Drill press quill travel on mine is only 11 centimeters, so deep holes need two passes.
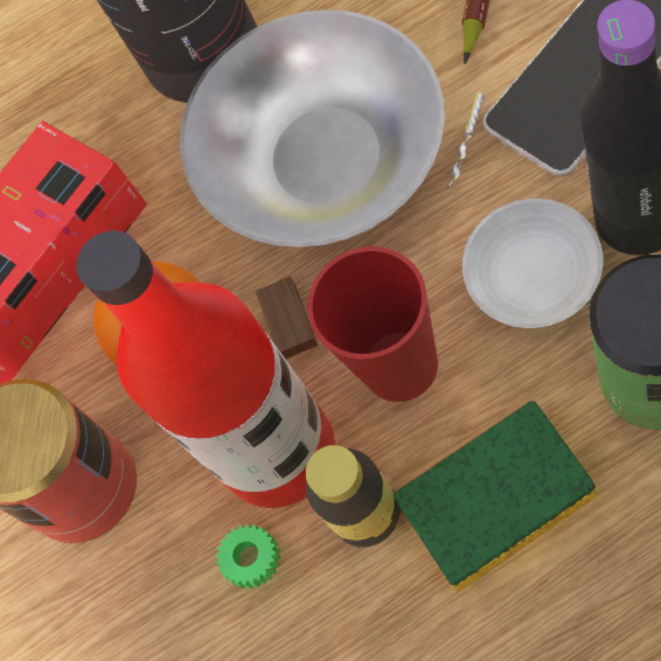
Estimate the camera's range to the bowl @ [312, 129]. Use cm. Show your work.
Physical span ≈ 17.9 cm
Edges: (182, 161), (442, 96)
Apparent span = √((442 - 182)² + (161 - 96)²) = 268 px
Focal length ≈ 1470 px
Distance from the camera = focal length × physical span / apparent span = 1470 × 17.9 / 268 = 98.2 cm
